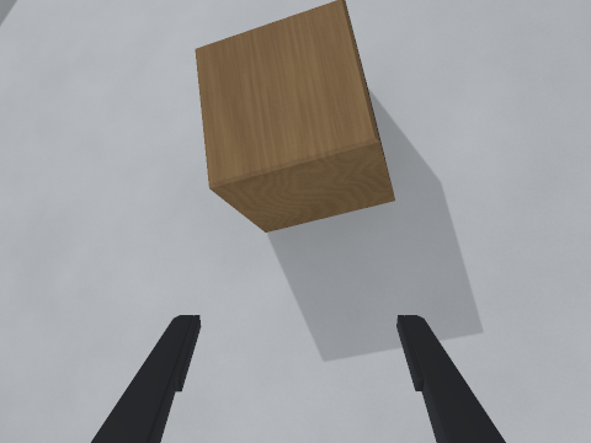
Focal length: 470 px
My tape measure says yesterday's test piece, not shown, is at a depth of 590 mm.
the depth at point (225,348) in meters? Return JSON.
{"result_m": 0.19}

